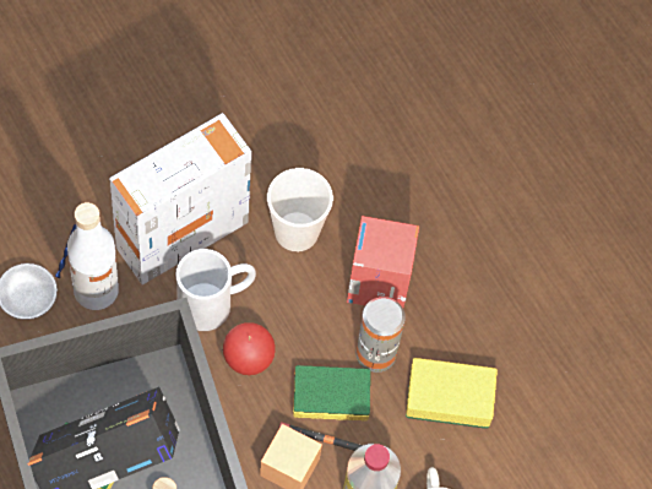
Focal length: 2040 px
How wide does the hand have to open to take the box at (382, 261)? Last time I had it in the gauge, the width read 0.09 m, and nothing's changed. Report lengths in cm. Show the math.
Physical span ~ 9.0 cm, as given
No estimate is needed, so the answer is 9.0 cm.
